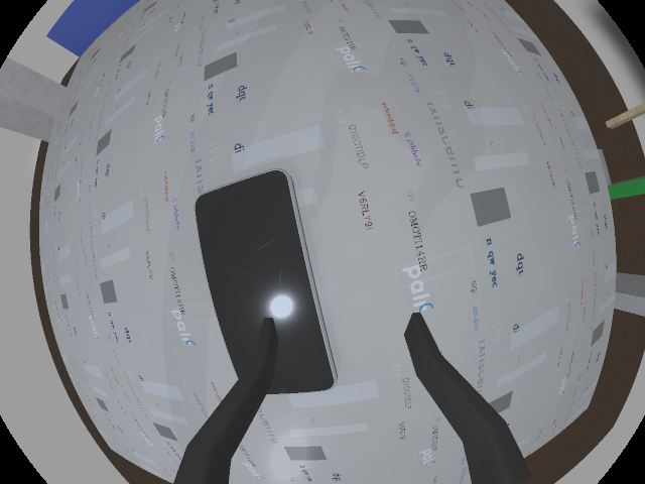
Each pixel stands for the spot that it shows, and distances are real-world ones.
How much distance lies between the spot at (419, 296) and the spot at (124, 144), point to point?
The straight-line distance between the spot at (419, 296) and the spot at (124, 144) is 12 inches.
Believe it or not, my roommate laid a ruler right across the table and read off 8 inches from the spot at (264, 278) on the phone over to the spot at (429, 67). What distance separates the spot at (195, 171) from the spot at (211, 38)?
In the real scene, the spot at (195, 171) and the spot at (211, 38) are separated by 6.4 inches, point to point.
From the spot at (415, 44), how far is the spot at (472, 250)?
Taking depth into account, the spot at (415, 44) and the spot at (472, 250) are 6.9 inches apart.
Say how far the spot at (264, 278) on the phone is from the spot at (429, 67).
The spot at (264, 278) on the phone and the spot at (429, 67) are 8 inches apart.
